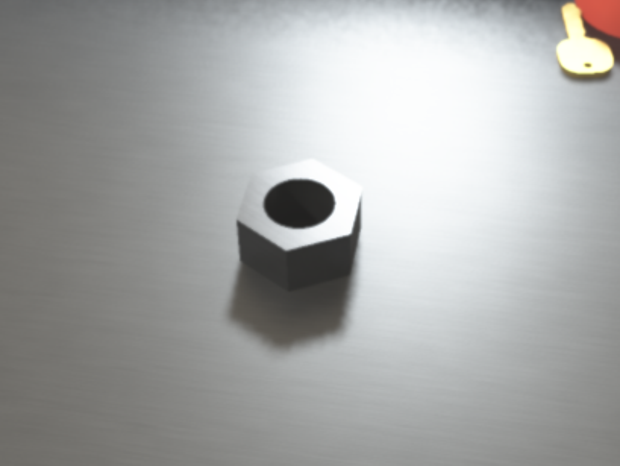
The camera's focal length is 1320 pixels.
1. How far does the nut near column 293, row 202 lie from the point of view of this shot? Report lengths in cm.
46.1 cm
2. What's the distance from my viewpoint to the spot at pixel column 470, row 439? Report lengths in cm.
40.1 cm
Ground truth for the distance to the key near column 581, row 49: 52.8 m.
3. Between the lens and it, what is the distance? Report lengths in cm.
52.8 m can't be right. It looks like about 52.8 cm.
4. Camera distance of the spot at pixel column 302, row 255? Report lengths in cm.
43.4 cm
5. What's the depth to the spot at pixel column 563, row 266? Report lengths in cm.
45 cm
